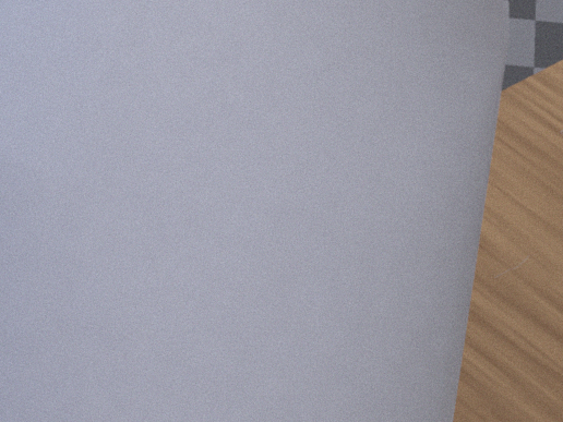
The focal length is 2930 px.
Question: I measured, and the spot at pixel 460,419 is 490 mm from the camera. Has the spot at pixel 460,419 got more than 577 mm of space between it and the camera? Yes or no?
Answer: no

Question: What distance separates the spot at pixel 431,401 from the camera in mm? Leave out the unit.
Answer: 314

